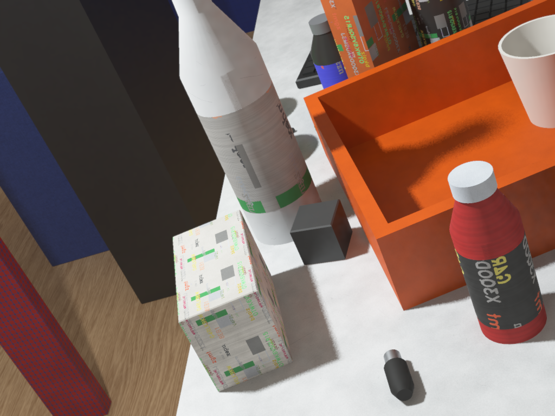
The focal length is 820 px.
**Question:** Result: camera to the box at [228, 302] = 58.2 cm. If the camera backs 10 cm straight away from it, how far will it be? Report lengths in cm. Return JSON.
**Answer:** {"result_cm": 68.2}

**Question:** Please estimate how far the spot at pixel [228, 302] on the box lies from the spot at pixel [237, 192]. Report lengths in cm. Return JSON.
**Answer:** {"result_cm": 17.7}

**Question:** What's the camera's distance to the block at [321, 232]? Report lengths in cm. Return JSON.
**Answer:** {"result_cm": 68.6}

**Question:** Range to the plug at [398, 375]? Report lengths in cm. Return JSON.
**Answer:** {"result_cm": 54.5}

